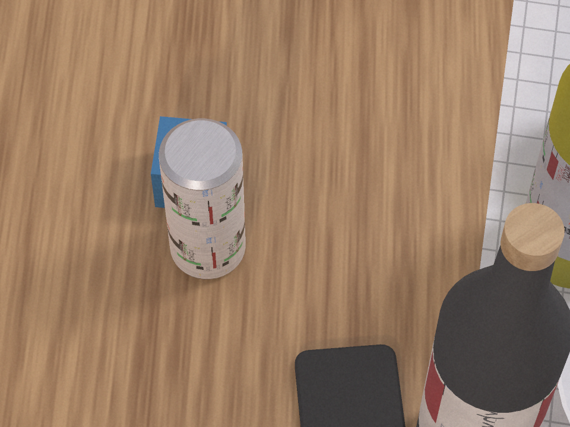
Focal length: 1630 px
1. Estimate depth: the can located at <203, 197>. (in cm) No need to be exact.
103
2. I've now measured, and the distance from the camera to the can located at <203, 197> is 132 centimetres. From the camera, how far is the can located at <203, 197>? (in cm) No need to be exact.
132
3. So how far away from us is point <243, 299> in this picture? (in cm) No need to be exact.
145
